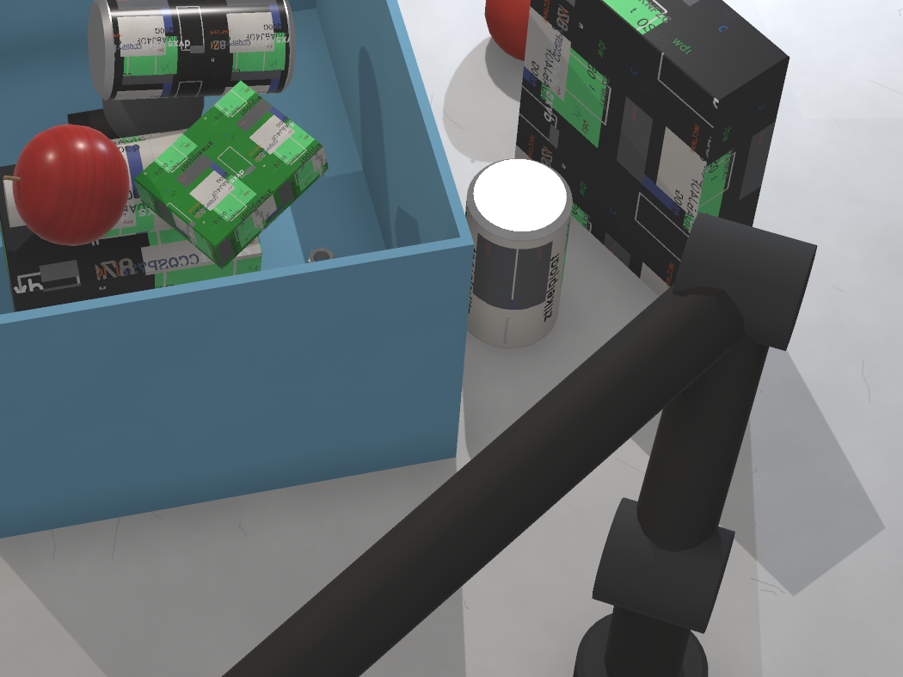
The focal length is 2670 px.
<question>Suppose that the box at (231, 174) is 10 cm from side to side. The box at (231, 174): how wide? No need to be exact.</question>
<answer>10 cm.</answer>
